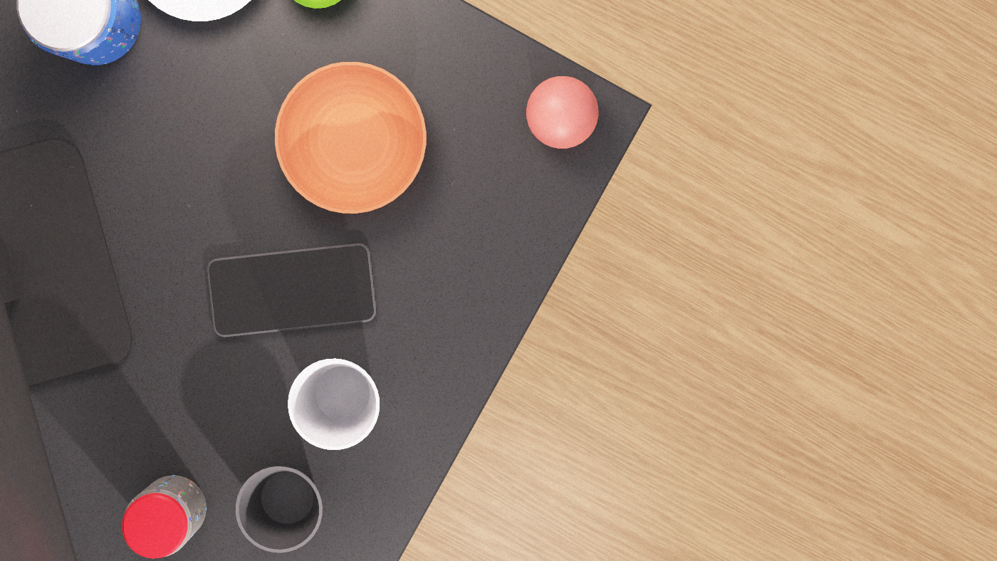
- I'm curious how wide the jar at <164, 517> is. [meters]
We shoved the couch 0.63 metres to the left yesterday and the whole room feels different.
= 0.06
